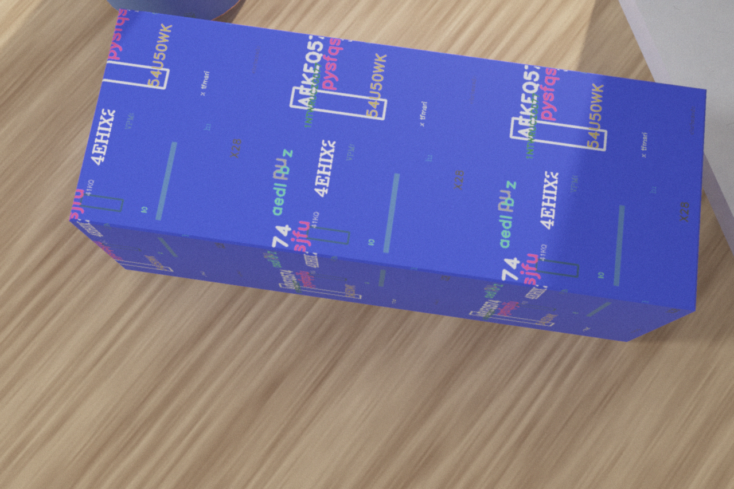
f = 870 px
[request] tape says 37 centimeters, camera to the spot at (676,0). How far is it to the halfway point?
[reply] That would be 18.5 centimeters.
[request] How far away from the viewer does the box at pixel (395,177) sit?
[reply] The camera is 28.5 centimeters from the box at pixel (395,177).
